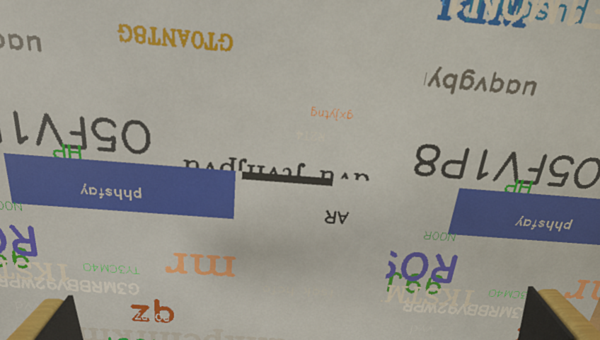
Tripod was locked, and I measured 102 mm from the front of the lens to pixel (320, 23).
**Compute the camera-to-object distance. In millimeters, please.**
102 mm.

